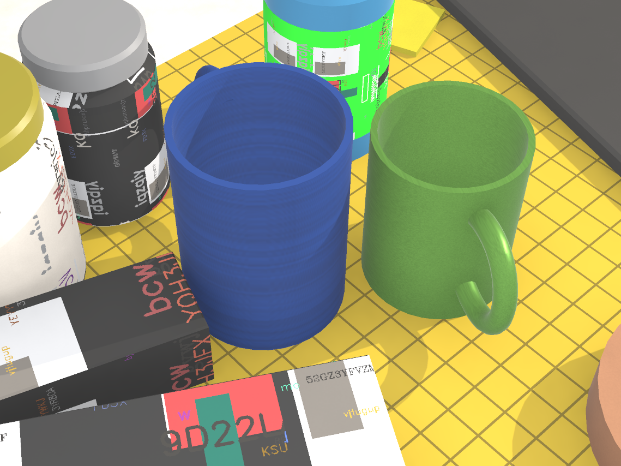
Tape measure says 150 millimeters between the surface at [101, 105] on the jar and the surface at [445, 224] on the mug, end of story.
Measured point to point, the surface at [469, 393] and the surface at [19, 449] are 181 millimeters apart.
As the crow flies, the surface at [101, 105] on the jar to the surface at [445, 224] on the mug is 150 millimeters.
